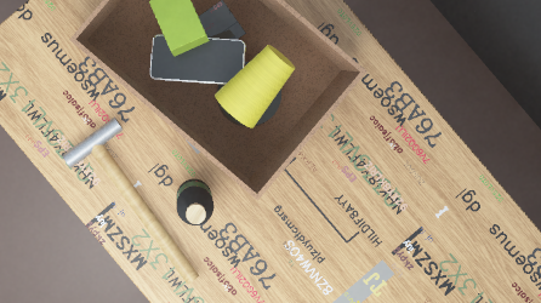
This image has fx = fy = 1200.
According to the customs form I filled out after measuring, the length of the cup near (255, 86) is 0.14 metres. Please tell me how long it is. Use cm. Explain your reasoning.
Actual size ≈ 14.0 cm (from the question)
Answer: 14.0 cm
